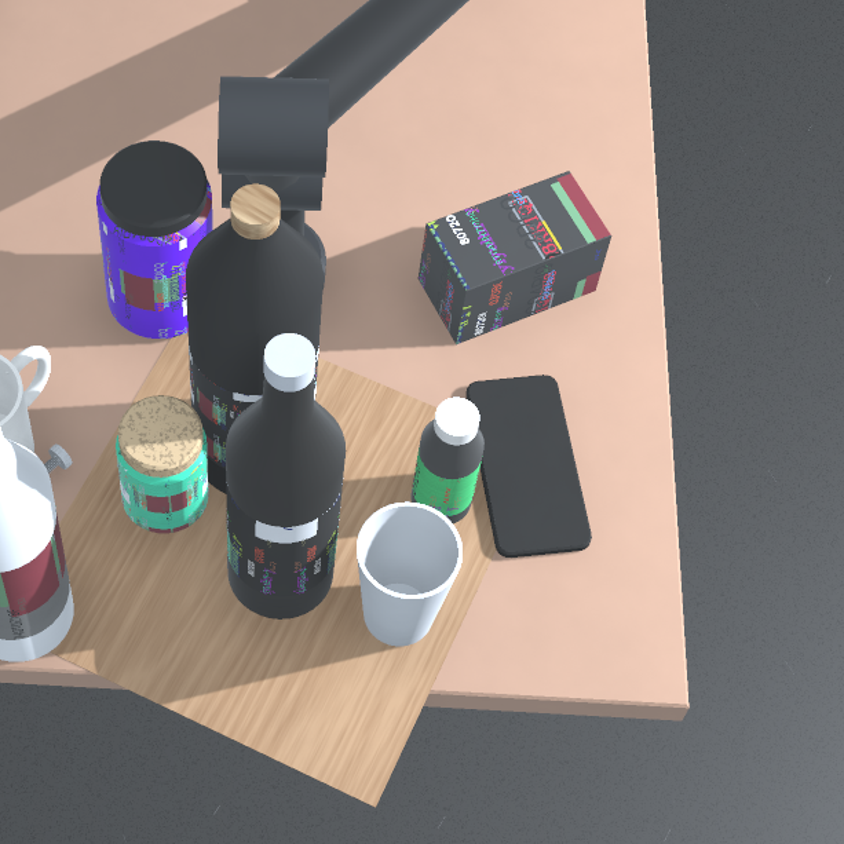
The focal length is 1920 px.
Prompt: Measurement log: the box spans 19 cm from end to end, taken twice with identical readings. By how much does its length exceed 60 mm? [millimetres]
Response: 130

